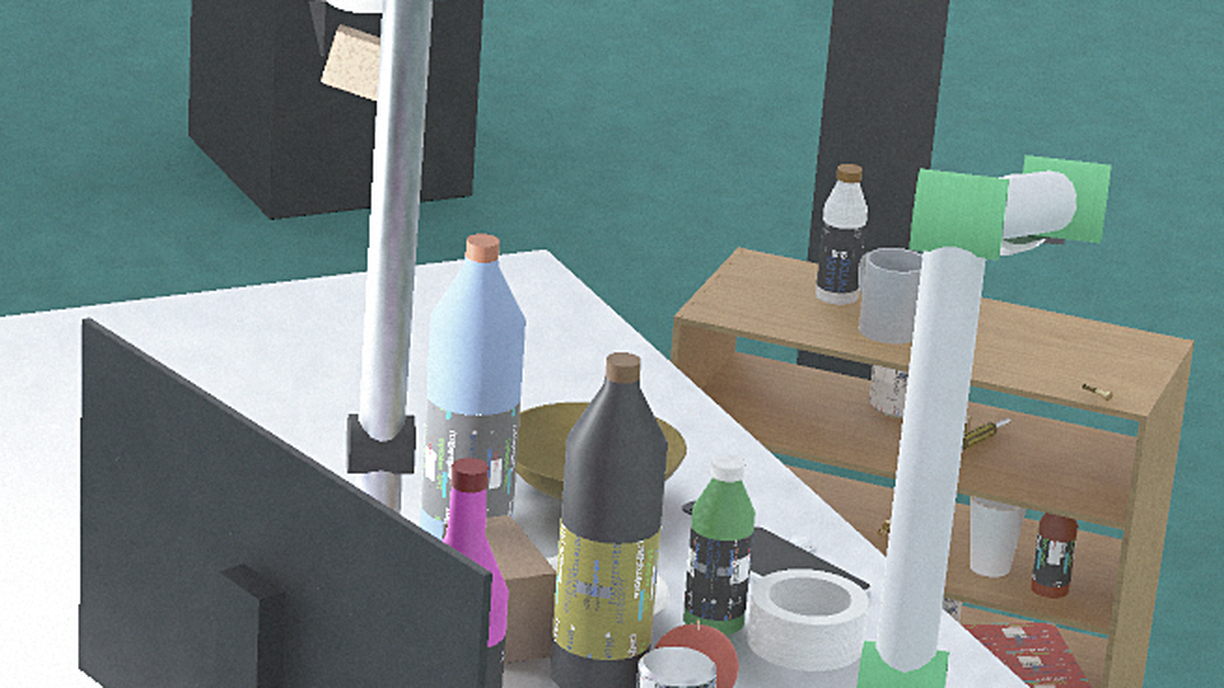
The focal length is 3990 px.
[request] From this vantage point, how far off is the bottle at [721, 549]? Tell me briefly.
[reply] Somewhere near 361 centimetres.
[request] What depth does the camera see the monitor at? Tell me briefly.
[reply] 312 centimetres.
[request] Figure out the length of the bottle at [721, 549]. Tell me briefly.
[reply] Probably 16 centimetres.
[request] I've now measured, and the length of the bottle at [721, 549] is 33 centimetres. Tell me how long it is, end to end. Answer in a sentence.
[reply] It's 33 centimetres long.
